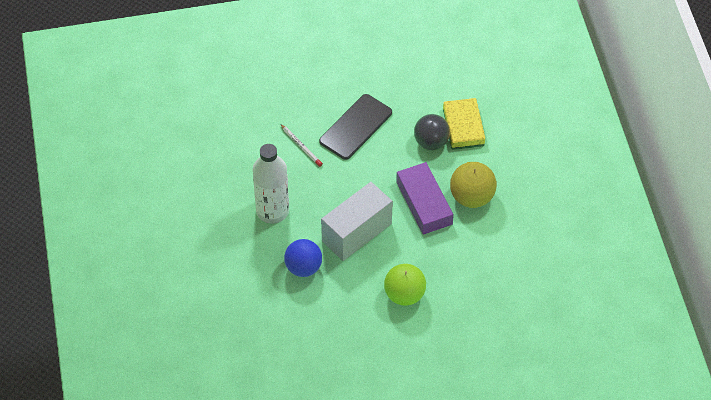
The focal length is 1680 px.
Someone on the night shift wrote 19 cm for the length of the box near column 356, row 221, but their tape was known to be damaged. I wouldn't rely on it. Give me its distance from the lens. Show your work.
True size ~ 13.9 cm
Edge pixels: (325, 244), (388, 197)
Size in pixels = sqrt((388 - 325)**2 + (244 - 197)**2) = 79 px
Depth = focal length * true size / size in pixels = 1680 * 13.9 / 79 = 295.6 cm
